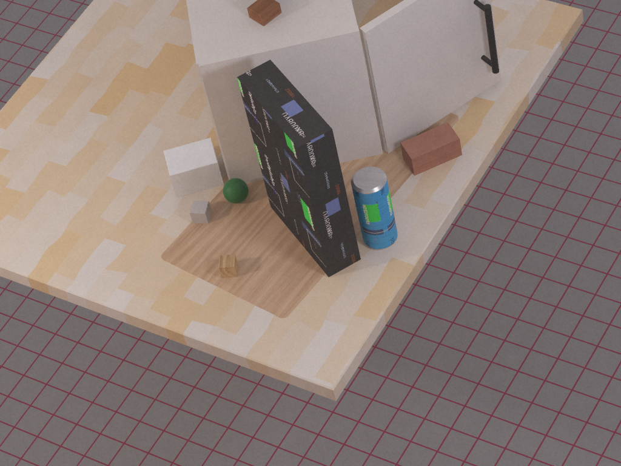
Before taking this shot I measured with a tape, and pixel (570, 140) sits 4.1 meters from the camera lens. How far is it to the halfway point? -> 2.05 meters.
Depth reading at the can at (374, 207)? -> 3.03 meters.
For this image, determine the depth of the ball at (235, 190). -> 3.19 meters.
